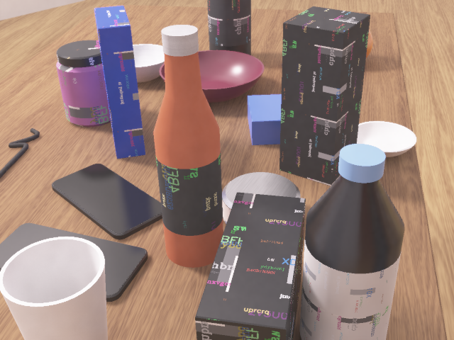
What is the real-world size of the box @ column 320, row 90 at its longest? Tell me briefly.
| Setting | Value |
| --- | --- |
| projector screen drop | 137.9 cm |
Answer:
I'd put the box @ column 320, row 90 at 20 cm.
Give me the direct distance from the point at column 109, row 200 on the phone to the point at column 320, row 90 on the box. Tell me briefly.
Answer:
27 cm
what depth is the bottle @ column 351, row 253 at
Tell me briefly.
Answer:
Its depth is about 38.2 cm.
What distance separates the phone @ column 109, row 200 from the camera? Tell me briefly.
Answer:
It's about 65.4 cm away.
